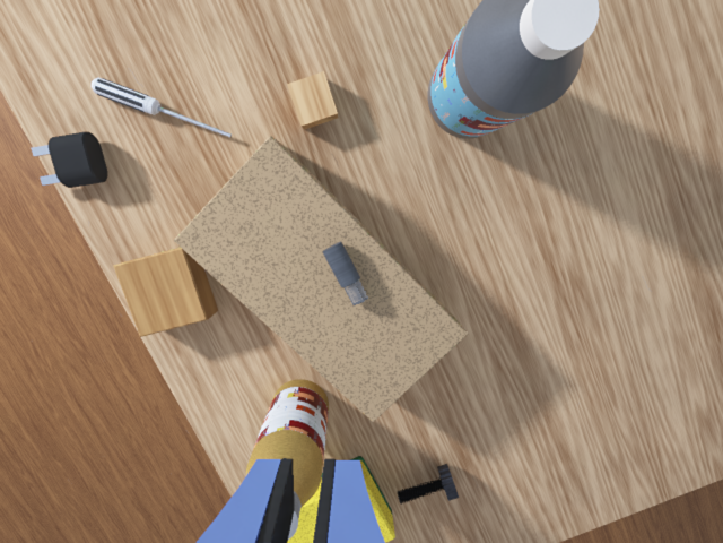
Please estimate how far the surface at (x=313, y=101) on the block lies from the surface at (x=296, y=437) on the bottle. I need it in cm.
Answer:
Around 24.3 cm
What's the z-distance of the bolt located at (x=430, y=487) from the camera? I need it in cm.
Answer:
Around 37.3 cm
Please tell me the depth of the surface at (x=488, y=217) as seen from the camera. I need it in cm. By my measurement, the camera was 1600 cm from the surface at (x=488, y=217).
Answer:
1600 cm can't be right. It looks like about 34.7 cm.
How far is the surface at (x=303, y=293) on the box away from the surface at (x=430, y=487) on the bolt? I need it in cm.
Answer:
Around 22.1 cm
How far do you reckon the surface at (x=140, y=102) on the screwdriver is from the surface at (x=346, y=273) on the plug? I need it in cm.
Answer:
Around 20.6 cm
